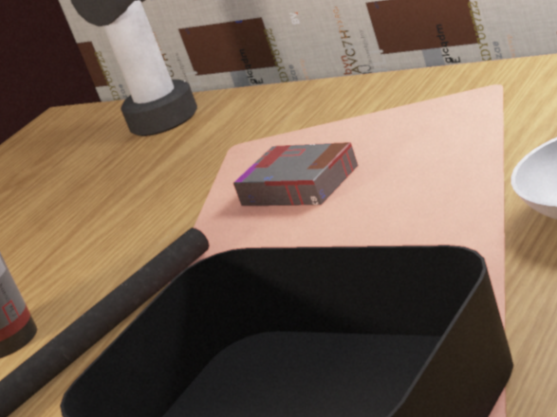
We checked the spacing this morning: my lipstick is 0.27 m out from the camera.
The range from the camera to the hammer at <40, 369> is 0.924 m.
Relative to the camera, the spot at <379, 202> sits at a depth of 1.037 m.
